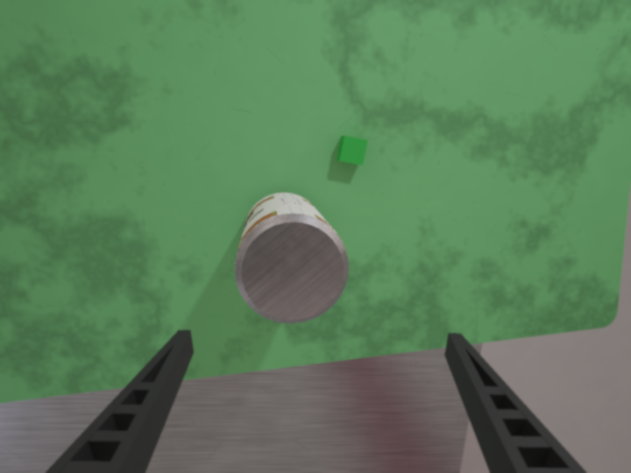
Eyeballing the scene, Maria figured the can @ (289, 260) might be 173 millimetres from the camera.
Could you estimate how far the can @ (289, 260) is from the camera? 229 millimetres
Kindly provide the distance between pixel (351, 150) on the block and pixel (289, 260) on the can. 136 millimetres
